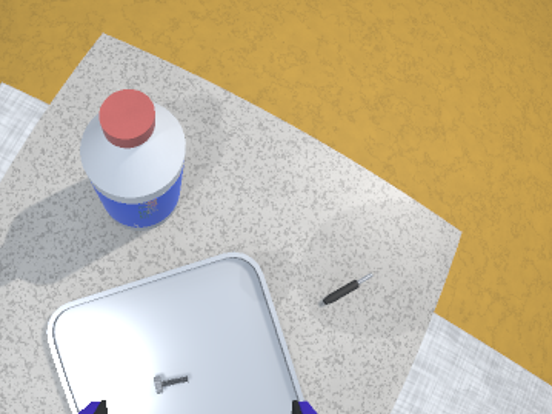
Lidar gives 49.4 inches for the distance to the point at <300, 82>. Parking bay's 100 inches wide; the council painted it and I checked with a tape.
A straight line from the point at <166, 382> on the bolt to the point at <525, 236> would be 56.1 inches long.
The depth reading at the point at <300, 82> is 49.4 inches.
